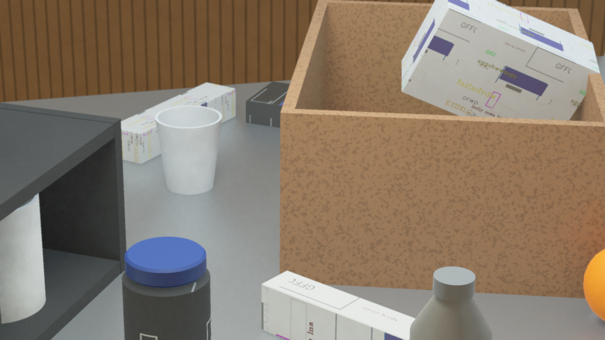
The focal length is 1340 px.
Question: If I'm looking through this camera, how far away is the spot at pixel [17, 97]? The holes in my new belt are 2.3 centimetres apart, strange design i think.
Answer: About 400.1 centimetres

